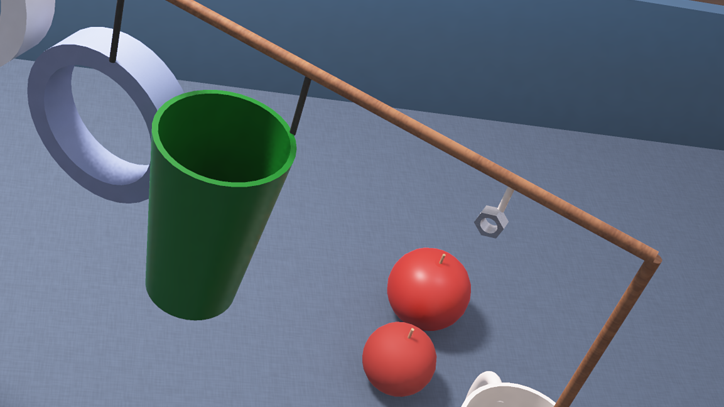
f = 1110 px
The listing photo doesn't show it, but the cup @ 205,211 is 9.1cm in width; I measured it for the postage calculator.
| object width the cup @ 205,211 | 9.1cm |
